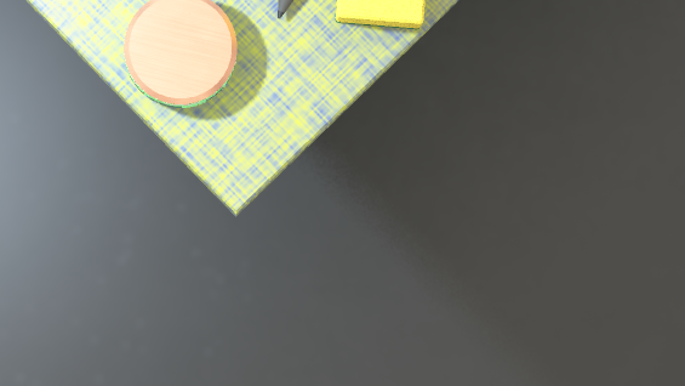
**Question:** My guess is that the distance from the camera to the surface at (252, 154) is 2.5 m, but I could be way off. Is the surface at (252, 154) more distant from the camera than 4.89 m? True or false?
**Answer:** false

